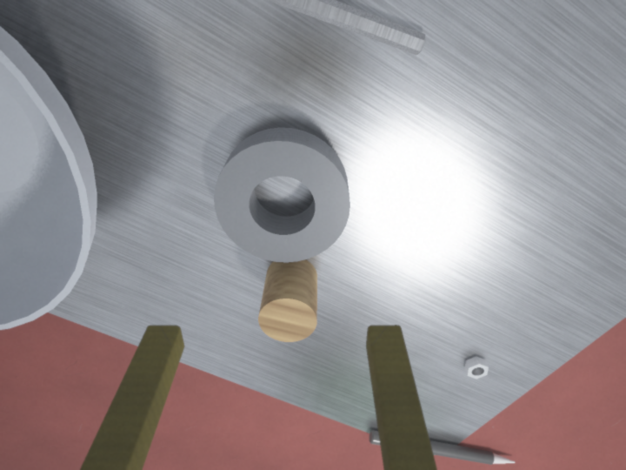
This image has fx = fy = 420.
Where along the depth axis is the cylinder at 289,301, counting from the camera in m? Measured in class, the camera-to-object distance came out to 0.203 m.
0.203
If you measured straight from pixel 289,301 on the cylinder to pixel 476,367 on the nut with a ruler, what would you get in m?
0.15
